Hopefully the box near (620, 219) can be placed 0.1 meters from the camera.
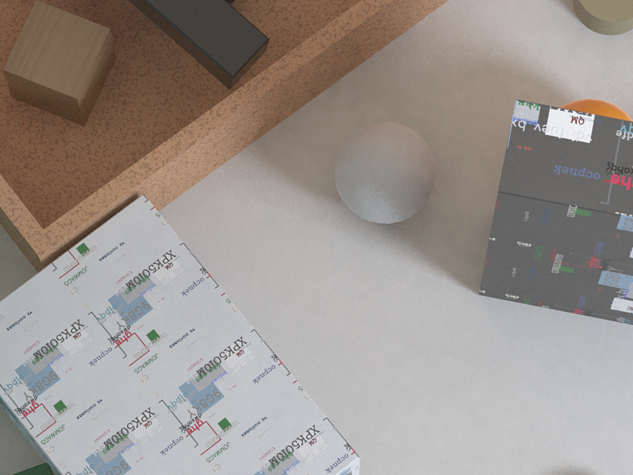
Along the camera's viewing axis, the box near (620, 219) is 1.55 meters out.
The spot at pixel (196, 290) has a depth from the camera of 1.69 meters.
